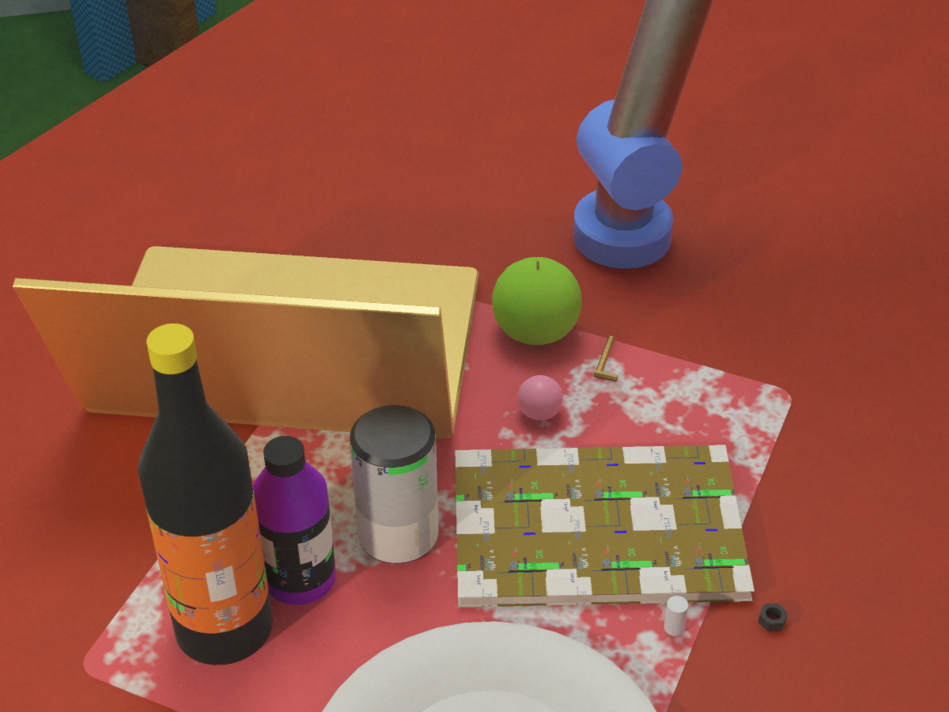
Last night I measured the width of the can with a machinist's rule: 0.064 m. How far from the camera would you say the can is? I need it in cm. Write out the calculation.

True span = 6.4 cm (your figure)
Endpoints: (354, 486), (437, 482)
Span in the image = √((437 - 354)² + (486 - 482)²) = 83 px
Focal length ≈ 1530 px
Depth = focal length · true span / span in the image = 1530 · 6.4 / 83 = 118.0 cm
